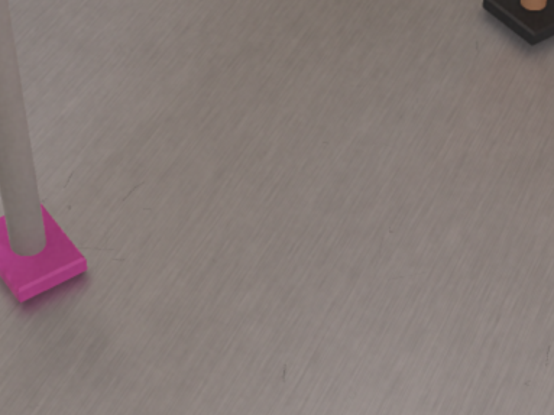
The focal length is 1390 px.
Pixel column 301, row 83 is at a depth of 114 cm.
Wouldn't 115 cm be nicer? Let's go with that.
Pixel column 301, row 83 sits 114 cm from the camera.
